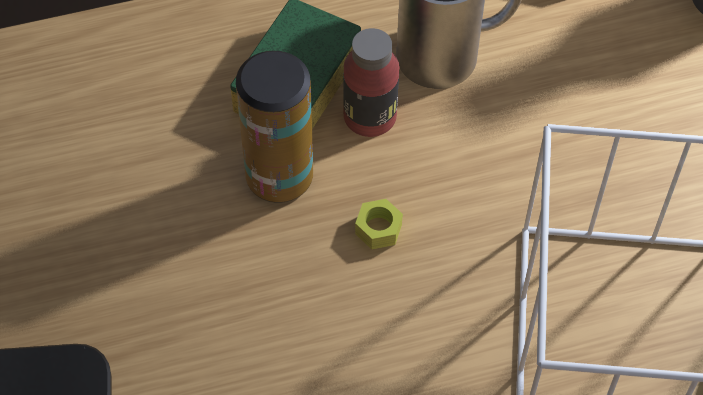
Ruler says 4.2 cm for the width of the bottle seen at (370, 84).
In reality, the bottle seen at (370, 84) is 4.2 cm wide.
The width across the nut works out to 3.4 cm.
